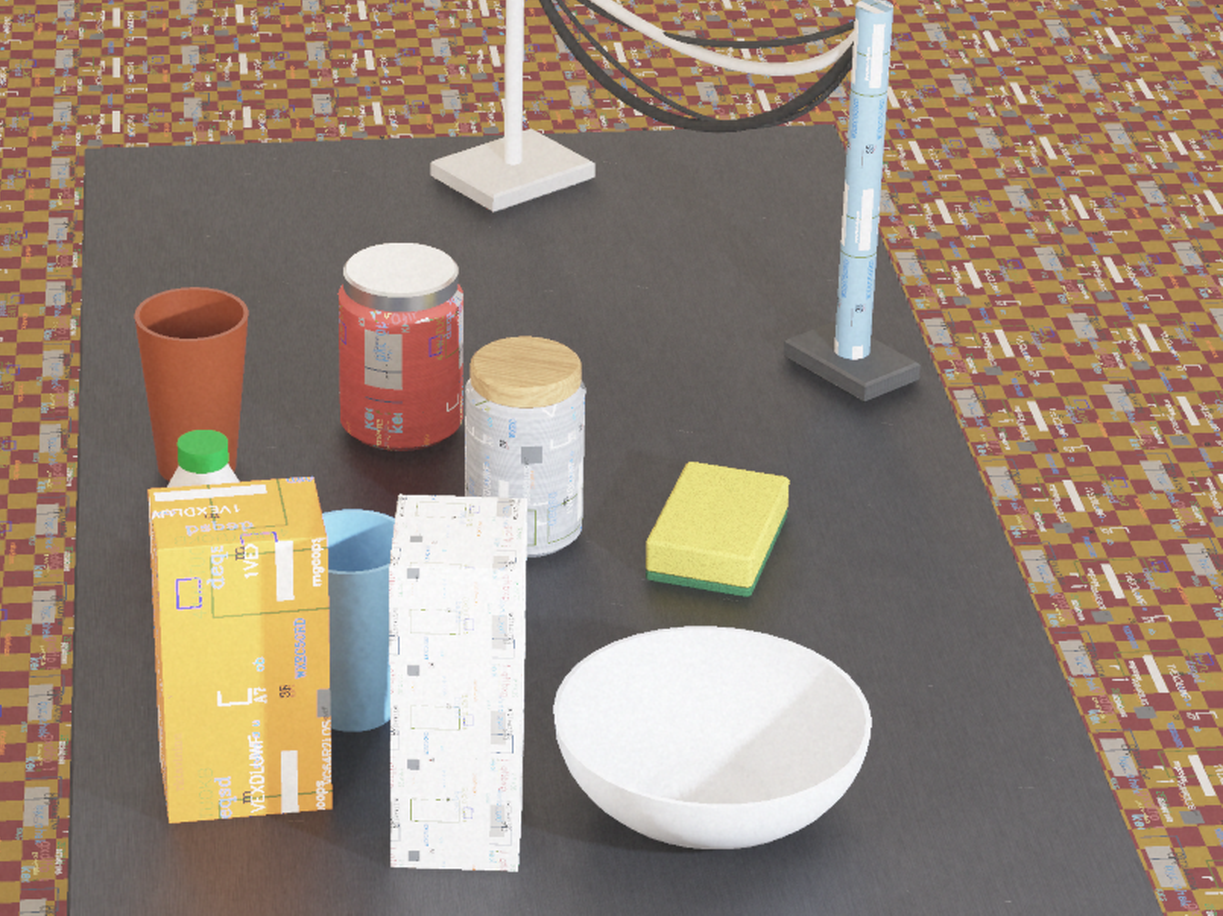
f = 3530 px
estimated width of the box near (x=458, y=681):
0.07 m
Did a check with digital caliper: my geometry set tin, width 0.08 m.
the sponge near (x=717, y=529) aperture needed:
0.07 m
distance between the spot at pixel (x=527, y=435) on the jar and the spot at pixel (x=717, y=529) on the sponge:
0.14 m
